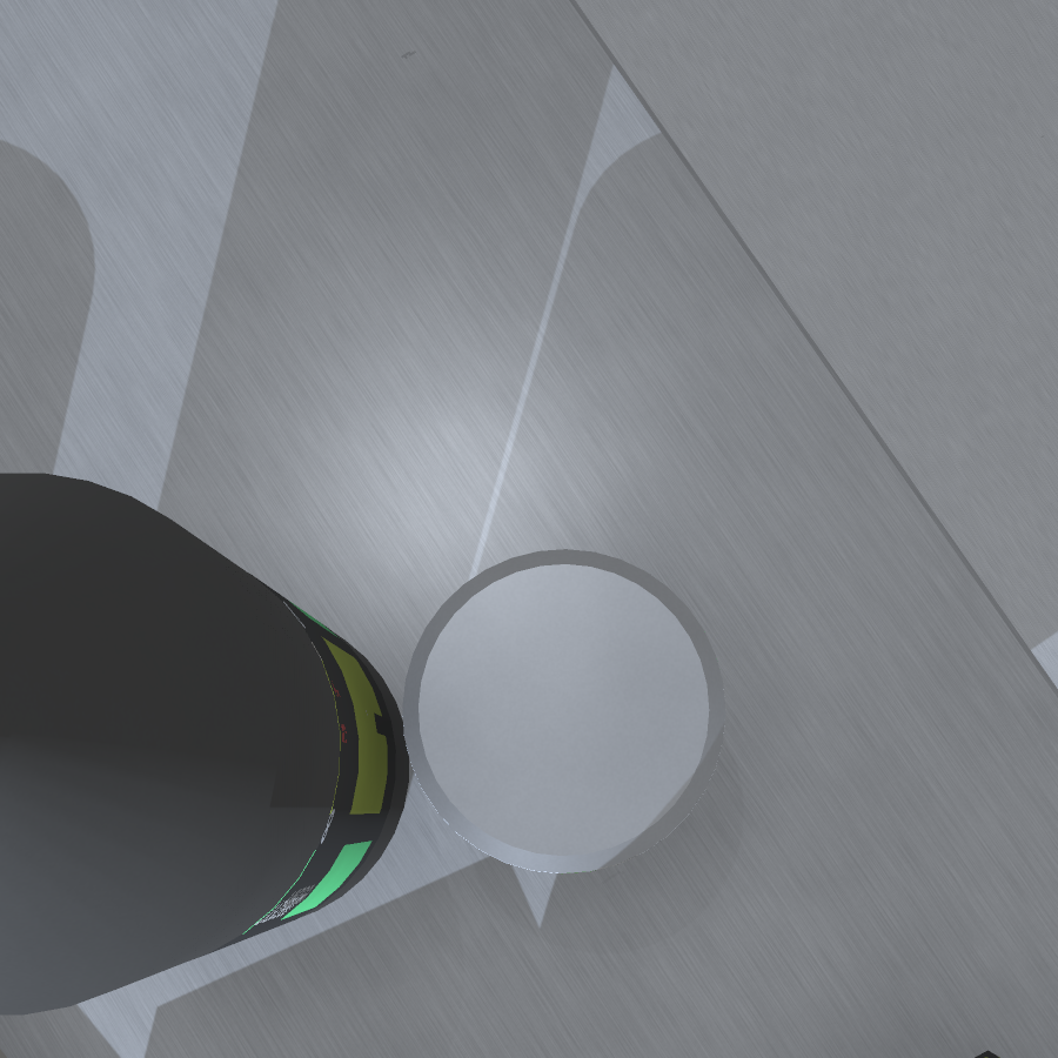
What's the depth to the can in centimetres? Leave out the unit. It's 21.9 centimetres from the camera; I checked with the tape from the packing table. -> 21.9
